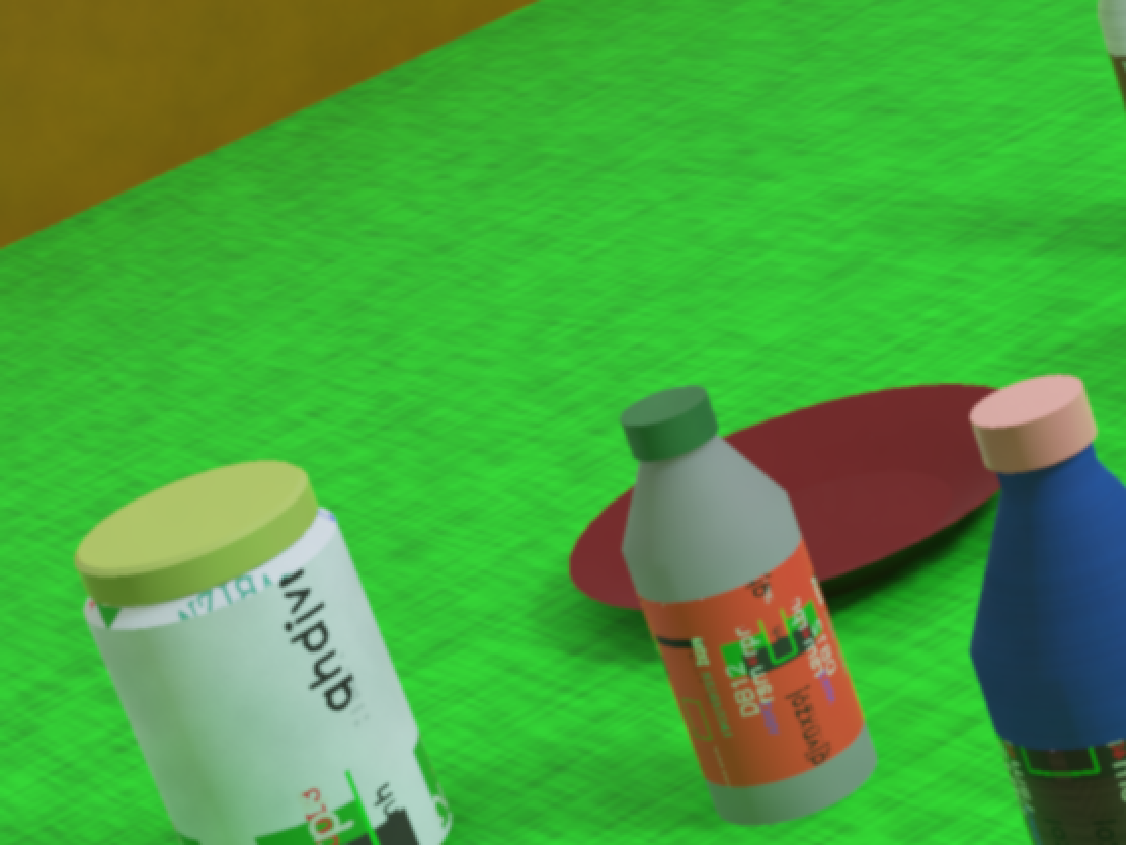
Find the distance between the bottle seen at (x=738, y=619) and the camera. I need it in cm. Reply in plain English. The bottle seen at (x=738, y=619) sits about 133 cm away.
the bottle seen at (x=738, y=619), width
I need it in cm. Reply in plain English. Something like 6 cm.
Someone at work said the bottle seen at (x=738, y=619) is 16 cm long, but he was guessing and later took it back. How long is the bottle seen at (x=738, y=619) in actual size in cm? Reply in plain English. Approximately 15 cm.
